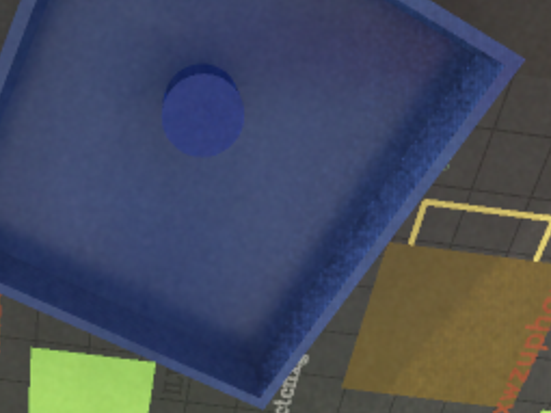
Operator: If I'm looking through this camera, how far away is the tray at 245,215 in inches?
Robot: 13.8 inches
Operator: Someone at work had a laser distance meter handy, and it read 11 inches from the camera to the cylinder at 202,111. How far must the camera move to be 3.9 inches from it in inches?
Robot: 7.1 inches
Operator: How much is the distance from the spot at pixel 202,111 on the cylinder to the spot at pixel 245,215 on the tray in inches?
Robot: 2.8 inches
